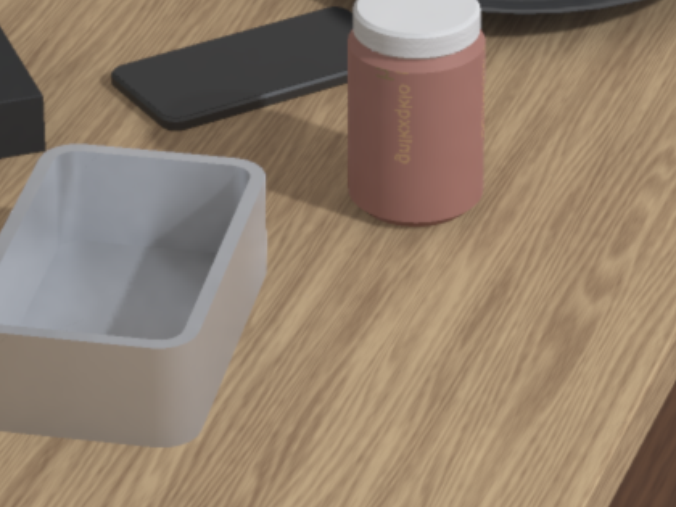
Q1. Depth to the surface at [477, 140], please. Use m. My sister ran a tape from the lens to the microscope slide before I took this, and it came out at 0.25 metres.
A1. ~2.27 metres.

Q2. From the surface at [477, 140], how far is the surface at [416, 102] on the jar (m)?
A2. ~0.05 metres.

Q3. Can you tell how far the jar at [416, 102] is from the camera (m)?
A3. ~2.24 metres.

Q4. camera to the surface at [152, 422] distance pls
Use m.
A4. ~2.09 metres.

